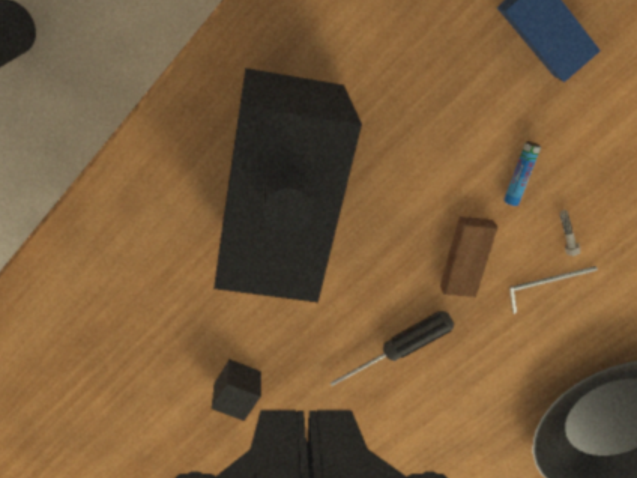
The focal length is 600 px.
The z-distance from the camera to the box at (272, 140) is 31 centimetres.
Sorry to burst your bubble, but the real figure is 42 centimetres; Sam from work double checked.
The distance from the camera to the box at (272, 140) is 42 centimetres.
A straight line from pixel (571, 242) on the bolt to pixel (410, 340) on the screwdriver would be 19 centimetres long.
